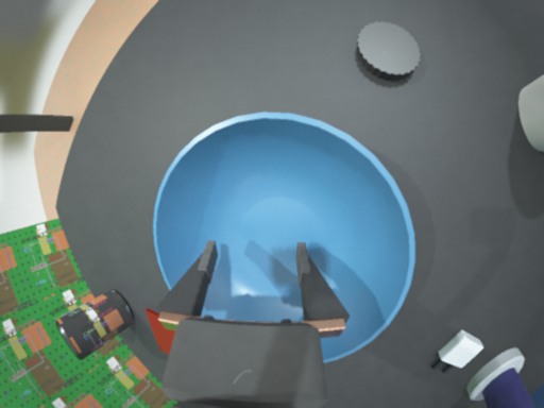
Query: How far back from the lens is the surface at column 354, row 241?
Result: about 13 centimeters
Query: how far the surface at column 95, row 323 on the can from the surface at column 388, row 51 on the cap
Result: about 42 centimeters
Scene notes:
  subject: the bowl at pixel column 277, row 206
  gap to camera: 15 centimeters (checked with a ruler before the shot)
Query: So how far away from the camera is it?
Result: 15 centimeters
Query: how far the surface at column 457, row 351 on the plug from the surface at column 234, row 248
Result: about 23 centimeters
